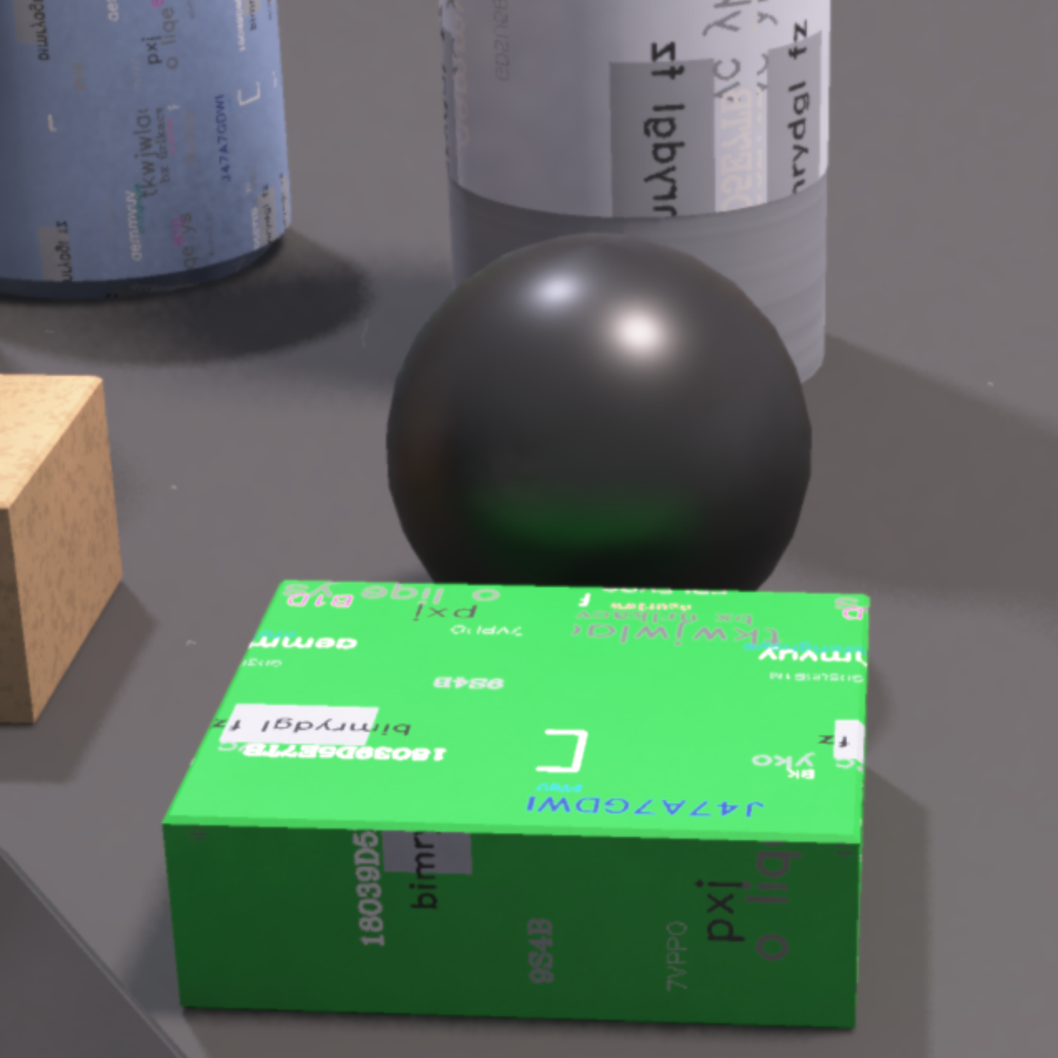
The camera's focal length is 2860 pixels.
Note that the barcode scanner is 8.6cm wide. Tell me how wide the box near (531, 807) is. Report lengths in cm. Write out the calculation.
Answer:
Distance ≈ 35.5 cm
Opposite edges: (178, 790), (863, 812)
Apparent size = √((863 - 178)² + (812 - 790)²) = 685 px
Physical size = distance · apparent size / focal length = 35.5 · 685 / 2860 = 8.5 cm
